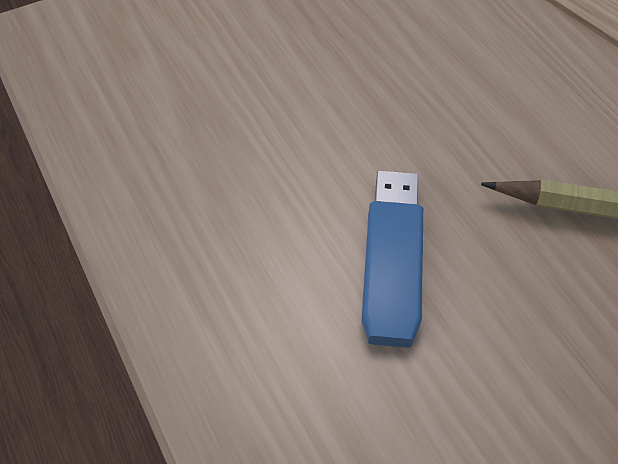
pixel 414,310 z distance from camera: 192mm.
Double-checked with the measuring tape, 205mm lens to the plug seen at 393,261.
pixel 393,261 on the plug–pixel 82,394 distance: 762mm.
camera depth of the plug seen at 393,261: 205mm.
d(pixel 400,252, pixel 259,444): 64mm.
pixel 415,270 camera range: 204mm.
